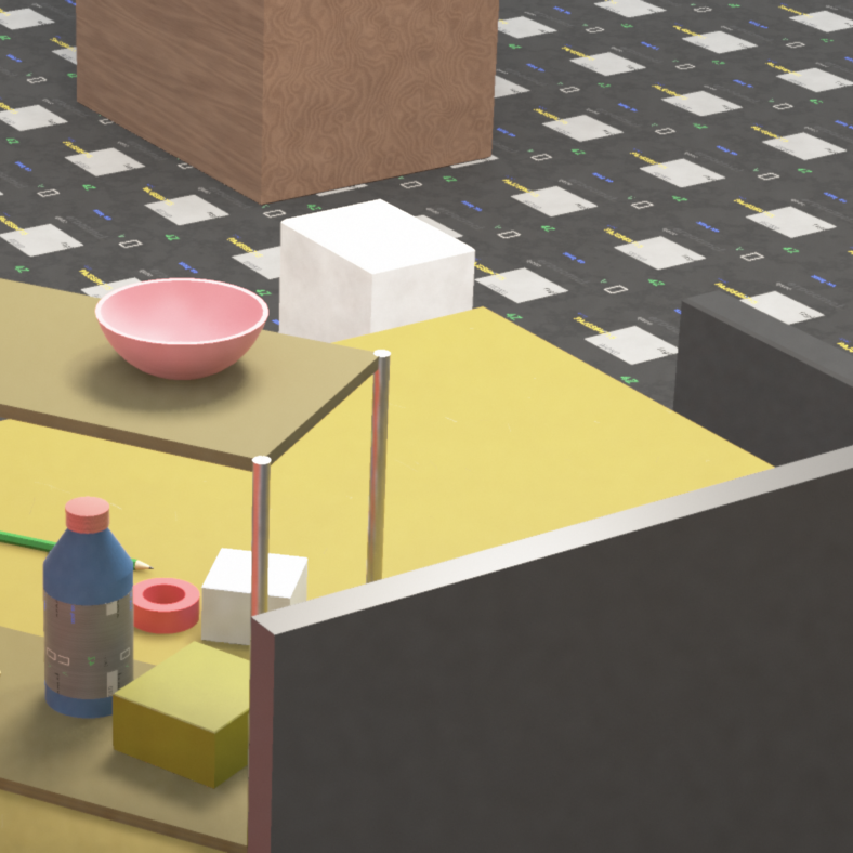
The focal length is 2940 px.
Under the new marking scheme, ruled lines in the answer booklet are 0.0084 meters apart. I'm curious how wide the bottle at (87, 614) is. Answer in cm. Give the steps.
Distance ~ 199.7 cm
Opposite edges: (44, 608), (133, 606)
Apparent size = sqrt((133 - 44)**2 + (608 - 606)**2) = 89 px
True size = distance * apparent size / focal length = 199.7 * 89 / 2940 = 6.0 cm
